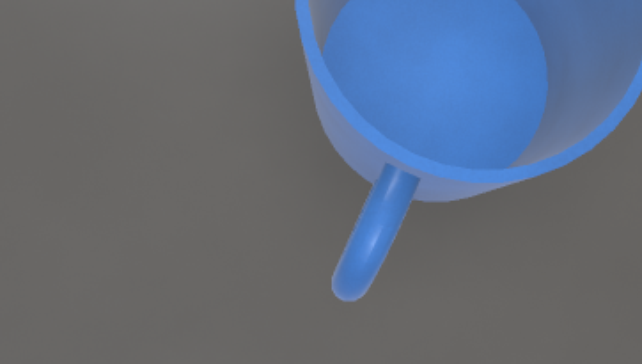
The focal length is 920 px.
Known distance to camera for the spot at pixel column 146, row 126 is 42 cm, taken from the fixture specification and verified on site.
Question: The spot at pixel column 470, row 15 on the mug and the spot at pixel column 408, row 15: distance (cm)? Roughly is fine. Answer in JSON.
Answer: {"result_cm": 3}

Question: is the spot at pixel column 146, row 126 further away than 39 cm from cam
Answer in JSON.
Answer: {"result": true}

